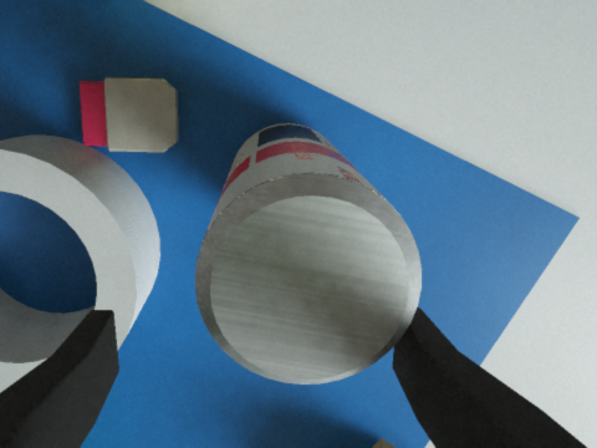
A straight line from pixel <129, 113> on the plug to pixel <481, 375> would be 0.179 m long.
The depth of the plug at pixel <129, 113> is 0.222 m.
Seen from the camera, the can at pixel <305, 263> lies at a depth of 0.113 m.
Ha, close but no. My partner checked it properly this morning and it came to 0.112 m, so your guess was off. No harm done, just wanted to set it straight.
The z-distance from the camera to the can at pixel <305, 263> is 0.112 m.
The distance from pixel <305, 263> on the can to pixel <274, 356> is 0.024 m.
